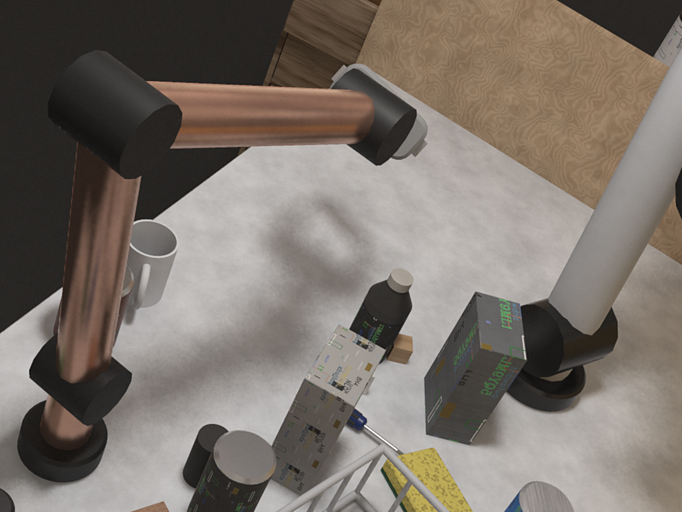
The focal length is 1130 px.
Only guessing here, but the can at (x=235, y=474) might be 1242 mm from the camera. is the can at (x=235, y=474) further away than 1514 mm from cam nope
